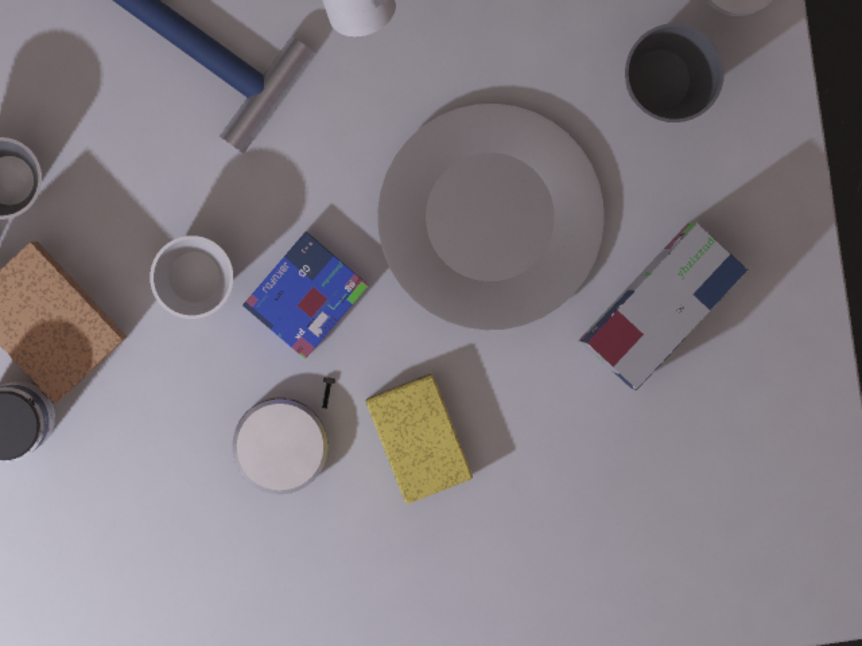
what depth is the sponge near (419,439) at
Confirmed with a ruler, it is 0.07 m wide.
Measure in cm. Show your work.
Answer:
Physical size = 7.0 cm (given)
Opposite edges: (385, 452), (451, 426)
Apparent size = sqrt((451 - 385)**2 + (452 - 426)**2) = 71 px
Focal length ~ 3120 px
Distance = focal length * physical size / apparent size = 3120 * 7.0 / 71 = 307.6 cm
